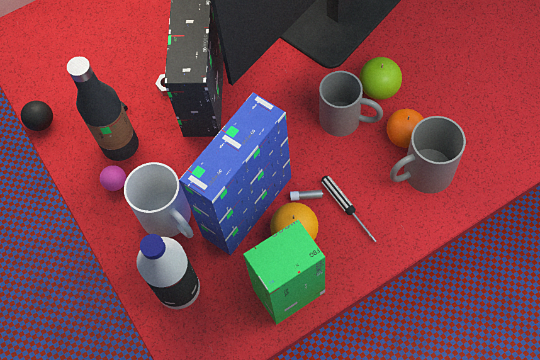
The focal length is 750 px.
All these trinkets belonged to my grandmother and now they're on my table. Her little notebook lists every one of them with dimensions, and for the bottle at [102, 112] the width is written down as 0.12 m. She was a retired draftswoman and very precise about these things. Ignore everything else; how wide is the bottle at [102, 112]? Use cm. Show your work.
Real span ≈ 12.0 cm (given)
No estimate is needed, so the answer is 12.0 cm.
